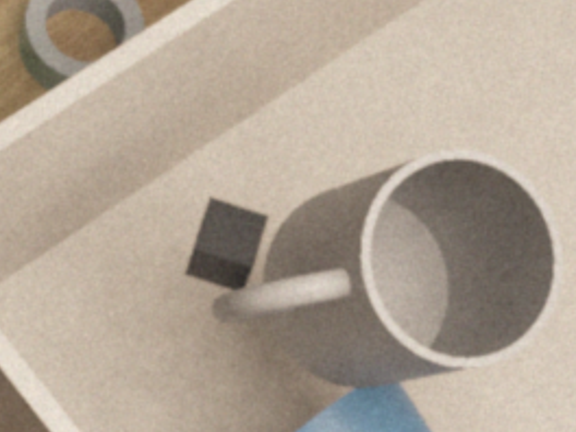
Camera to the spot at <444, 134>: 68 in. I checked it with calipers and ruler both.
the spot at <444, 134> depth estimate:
68 in.
